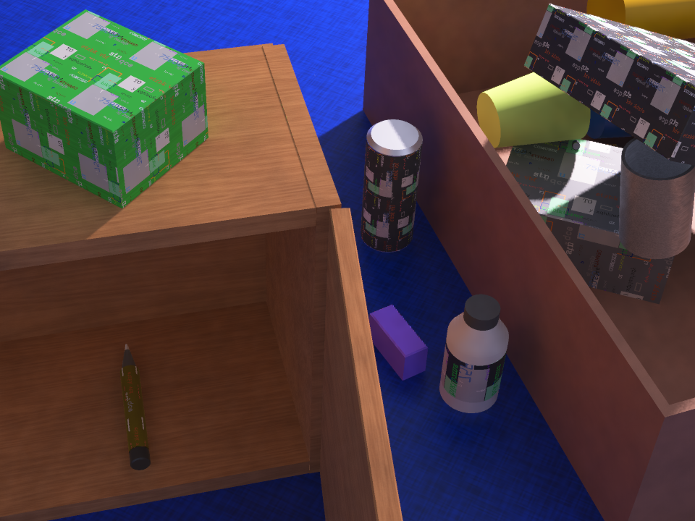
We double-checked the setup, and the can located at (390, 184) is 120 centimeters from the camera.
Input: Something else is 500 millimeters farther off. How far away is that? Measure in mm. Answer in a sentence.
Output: Going by the figure you gave, it's 1700 millimeters.
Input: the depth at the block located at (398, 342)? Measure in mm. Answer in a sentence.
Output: Measured from the camera, the block located at (398, 342) is 1137 millimeters away.
